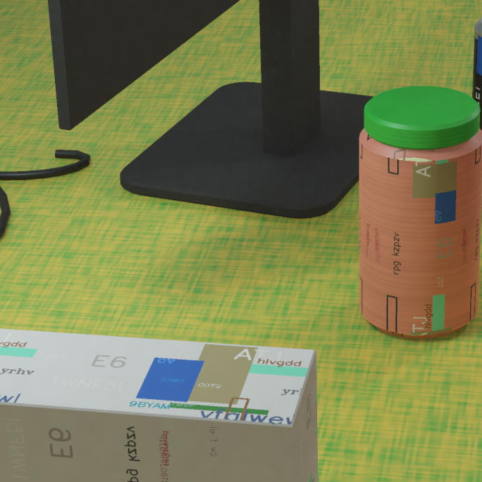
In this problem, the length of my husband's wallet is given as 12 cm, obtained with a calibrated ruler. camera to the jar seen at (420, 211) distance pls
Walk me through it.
Real span ~ 15.4 cm
Opposite edges: (421, 85), (421, 338)
Span in pixels = 338 - 85 = 253 px
Focal length ~ 1730 px
Depth = focal length * real span / span in pixels = 1730 * 15.4 / 253 = 105.3 cm
